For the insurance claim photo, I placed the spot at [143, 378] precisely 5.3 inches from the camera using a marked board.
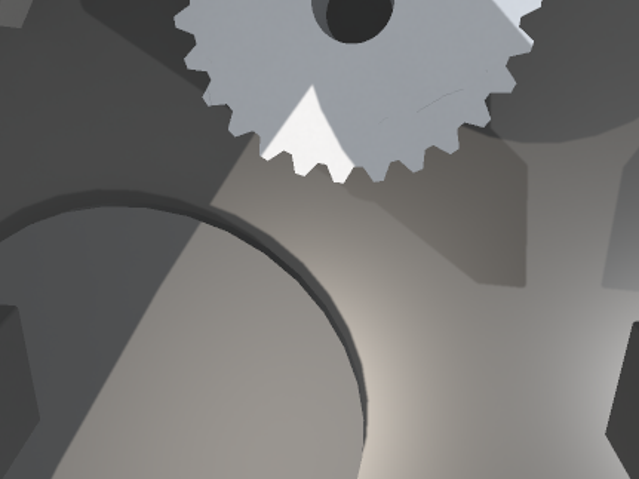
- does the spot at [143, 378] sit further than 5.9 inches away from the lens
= no
